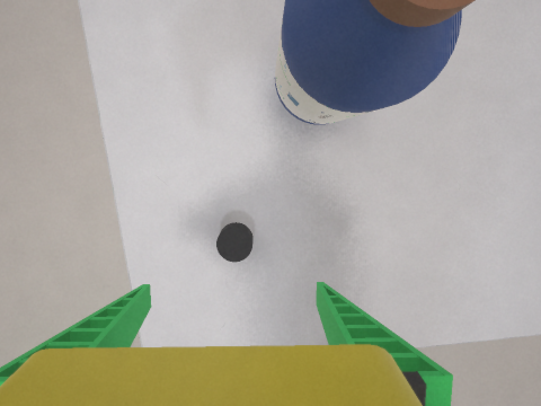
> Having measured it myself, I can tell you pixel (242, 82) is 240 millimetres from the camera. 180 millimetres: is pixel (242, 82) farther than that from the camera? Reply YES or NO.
YES
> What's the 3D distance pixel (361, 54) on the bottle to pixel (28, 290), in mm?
1295 millimetres
